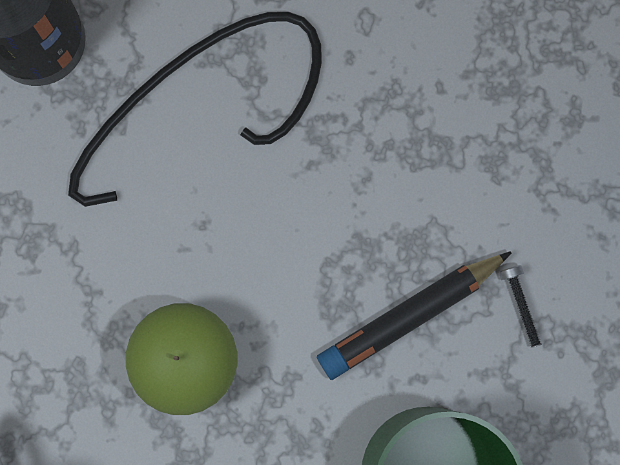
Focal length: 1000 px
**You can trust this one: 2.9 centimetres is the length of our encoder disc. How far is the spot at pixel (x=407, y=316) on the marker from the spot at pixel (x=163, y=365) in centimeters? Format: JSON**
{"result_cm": 15.9}

